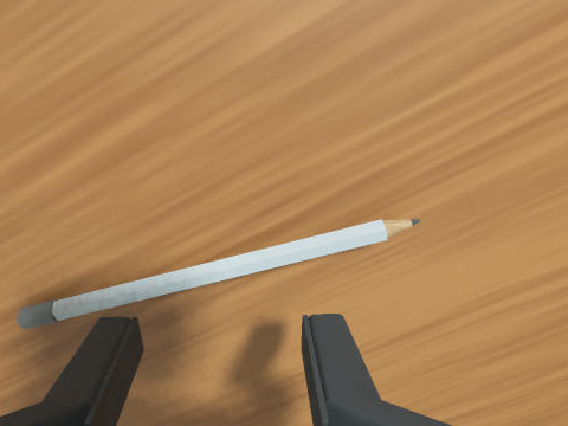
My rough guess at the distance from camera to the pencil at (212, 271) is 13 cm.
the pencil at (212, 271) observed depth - 10.3 cm
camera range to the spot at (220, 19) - 8.1 cm
